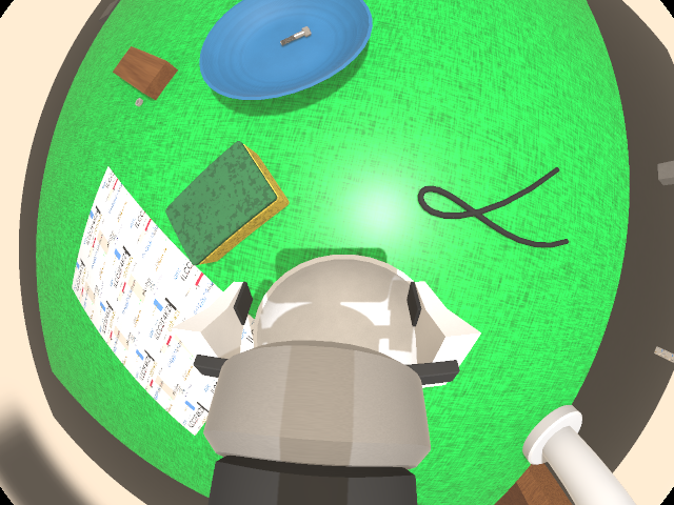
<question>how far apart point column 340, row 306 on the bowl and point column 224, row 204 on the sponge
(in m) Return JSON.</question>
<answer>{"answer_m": 0.12}</answer>
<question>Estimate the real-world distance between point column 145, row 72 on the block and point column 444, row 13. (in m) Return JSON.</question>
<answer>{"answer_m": 0.34}</answer>
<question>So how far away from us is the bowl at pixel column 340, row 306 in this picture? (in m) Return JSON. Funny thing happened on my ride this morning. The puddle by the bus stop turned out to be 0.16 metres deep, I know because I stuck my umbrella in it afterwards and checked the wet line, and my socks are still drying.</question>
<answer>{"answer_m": 0.2}</answer>
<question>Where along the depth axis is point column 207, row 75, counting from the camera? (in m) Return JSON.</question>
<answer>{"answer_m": 0.17}</answer>
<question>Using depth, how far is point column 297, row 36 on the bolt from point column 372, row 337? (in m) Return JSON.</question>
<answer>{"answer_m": 0.28}</answer>
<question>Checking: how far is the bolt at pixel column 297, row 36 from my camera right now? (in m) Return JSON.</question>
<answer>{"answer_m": 0.18}</answer>
